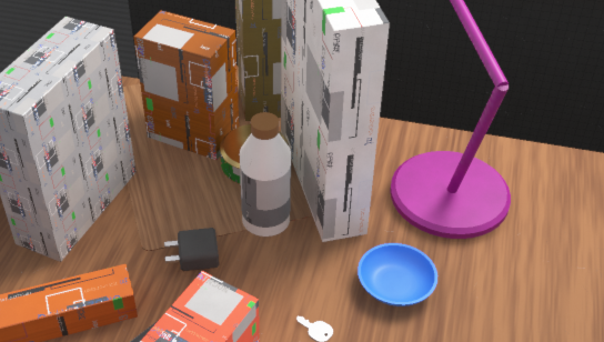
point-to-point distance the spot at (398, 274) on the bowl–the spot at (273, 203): 156 millimeters
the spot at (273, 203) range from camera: 936 millimeters
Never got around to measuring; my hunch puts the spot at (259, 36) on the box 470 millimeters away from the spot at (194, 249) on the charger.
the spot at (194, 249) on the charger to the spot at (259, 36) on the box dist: 282 millimeters
